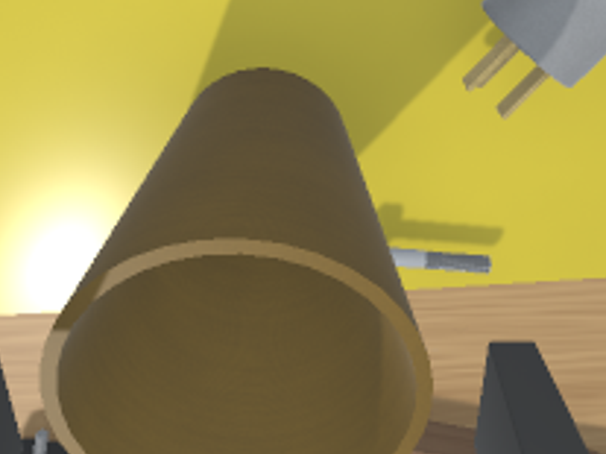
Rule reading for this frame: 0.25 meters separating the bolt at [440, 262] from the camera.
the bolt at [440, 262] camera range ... 0.25 meters
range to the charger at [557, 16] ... 0.18 meters
